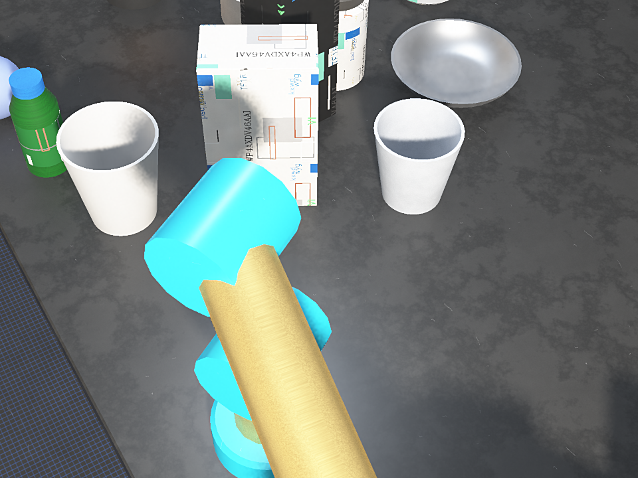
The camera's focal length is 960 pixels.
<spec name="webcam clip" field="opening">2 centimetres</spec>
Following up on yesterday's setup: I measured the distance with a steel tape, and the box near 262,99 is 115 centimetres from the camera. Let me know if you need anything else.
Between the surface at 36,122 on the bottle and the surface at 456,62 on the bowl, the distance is 64 centimetres.
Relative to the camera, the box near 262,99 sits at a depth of 115 centimetres.
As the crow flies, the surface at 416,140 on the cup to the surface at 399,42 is 23 centimetres.
